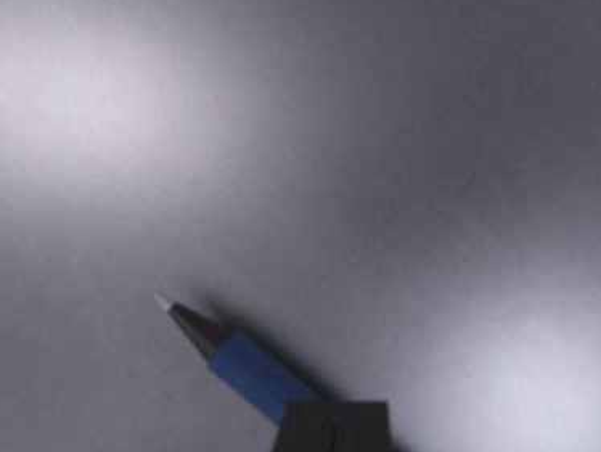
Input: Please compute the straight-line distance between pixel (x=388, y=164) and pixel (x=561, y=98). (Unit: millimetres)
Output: 54 mm
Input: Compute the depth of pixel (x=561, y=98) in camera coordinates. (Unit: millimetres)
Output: 123 mm
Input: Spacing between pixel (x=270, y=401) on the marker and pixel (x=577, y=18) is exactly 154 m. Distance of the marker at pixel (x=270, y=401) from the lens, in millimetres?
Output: 162 mm
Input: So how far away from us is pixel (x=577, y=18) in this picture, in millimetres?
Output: 119 mm
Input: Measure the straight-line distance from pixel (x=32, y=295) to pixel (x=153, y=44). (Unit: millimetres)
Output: 129 mm
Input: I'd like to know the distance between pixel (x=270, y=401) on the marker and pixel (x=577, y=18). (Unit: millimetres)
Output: That 154 m doesn't fit this picture. I'd estimate 154 mm.
